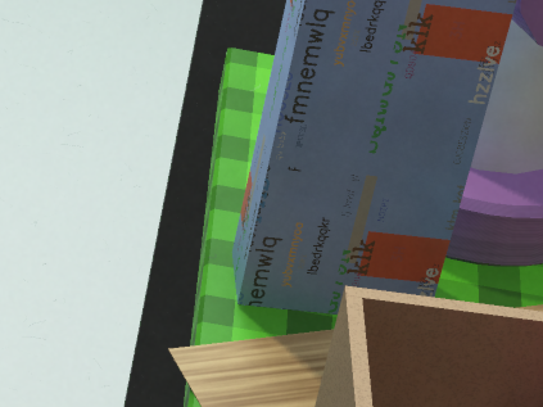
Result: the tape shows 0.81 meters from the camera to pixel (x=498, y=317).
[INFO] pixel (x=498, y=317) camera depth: 0.81 meters.
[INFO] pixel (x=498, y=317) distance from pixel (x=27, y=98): 1.26 meters.
